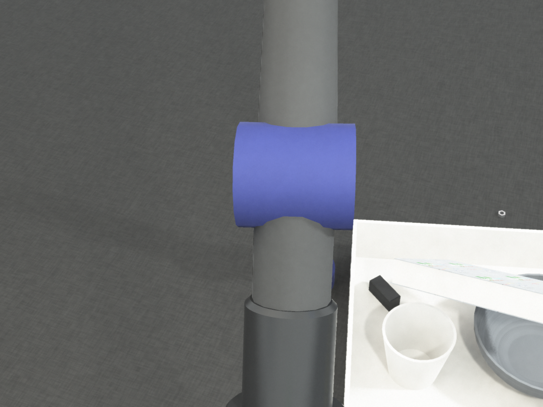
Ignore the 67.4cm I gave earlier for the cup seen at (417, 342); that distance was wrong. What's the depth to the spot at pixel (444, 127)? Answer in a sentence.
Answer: The spot at pixel (444, 127) sits about 126cm away.
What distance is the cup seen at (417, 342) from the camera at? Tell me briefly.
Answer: Close to 92.5cm.
